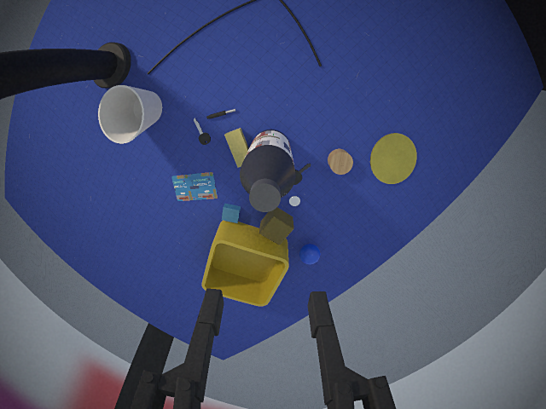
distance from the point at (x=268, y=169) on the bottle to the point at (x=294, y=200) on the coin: 209 millimeters
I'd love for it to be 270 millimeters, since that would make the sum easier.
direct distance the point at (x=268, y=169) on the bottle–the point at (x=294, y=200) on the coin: 209 millimeters
